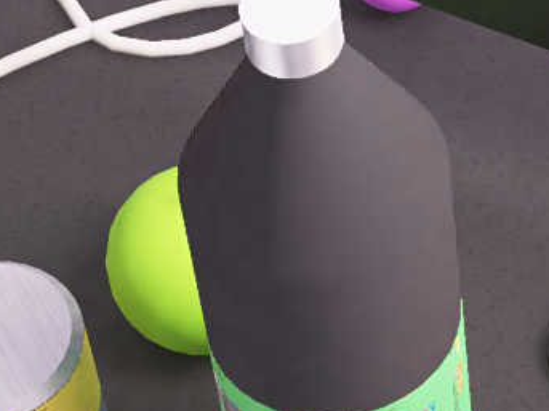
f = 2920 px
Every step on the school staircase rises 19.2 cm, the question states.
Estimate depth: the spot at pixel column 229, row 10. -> About 130.1 cm.
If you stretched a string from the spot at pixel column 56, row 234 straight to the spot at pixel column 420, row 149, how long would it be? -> Estimated: 34.2 cm.
